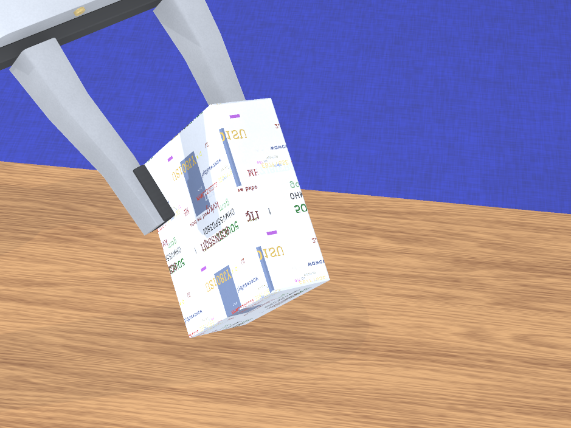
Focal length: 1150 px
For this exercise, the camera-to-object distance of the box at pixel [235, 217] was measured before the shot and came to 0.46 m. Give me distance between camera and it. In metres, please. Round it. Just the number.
0.46

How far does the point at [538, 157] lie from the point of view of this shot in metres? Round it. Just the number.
2.19

